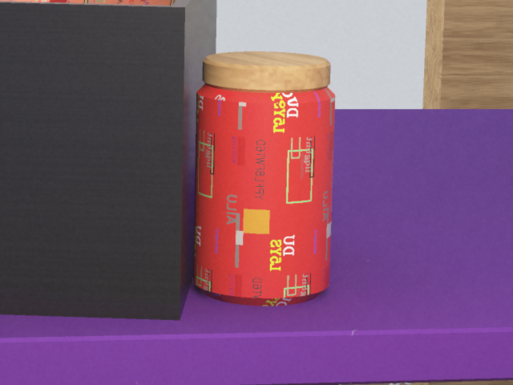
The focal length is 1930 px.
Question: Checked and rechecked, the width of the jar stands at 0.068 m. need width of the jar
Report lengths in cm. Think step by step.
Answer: Physical size = 6.8 cm (from the question)
Answer: 6.8 cm
